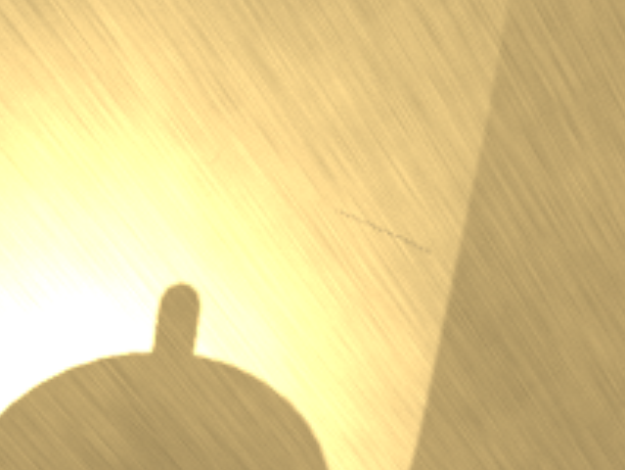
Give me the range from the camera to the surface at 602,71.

352 millimeters

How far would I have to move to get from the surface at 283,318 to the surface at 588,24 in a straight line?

111 millimeters

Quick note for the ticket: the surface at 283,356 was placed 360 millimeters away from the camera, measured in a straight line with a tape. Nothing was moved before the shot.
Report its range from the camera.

360 millimeters

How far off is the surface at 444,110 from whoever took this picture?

343 millimeters

